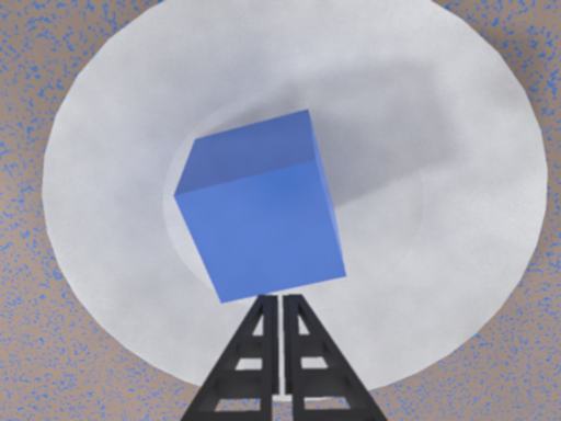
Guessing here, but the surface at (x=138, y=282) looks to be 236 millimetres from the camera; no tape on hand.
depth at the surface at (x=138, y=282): 227 millimetres
